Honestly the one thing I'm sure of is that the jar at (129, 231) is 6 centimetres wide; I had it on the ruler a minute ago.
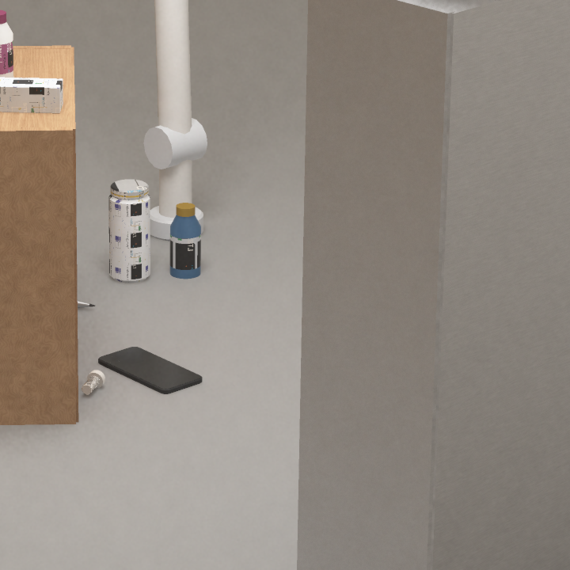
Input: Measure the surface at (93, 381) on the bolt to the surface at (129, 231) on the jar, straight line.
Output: 42 centimetres
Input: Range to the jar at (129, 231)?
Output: 429 centimetres
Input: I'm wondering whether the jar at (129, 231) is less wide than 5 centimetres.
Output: no
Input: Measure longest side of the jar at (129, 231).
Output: 15 centimetres
